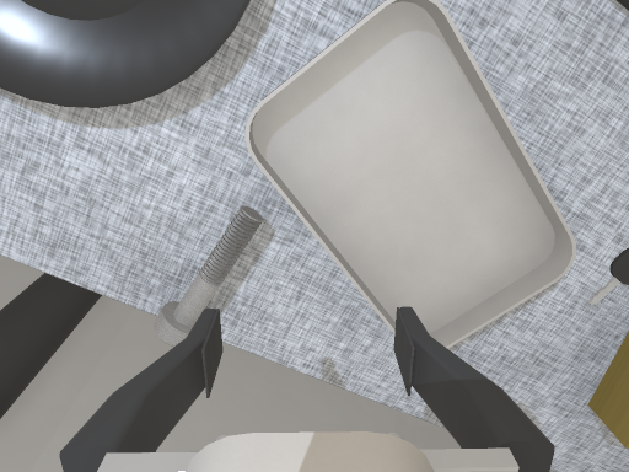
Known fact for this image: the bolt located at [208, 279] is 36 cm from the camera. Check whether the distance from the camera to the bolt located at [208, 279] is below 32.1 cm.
no
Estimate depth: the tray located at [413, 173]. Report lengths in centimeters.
36.2 cm
